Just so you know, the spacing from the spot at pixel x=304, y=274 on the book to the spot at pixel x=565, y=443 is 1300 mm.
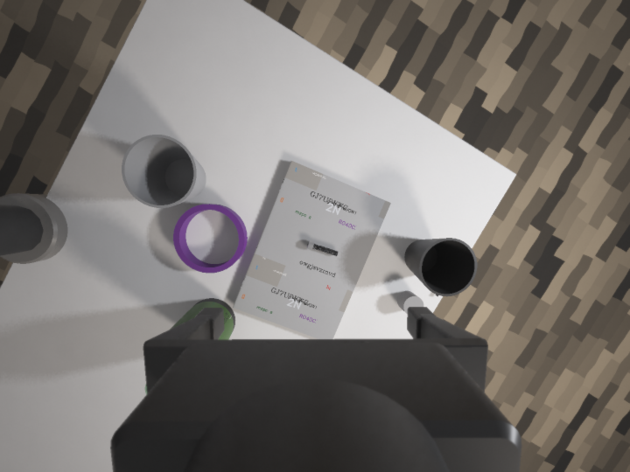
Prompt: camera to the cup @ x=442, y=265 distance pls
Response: about 323 mm

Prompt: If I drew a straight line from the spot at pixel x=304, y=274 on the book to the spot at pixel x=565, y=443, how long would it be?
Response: 1300 mm

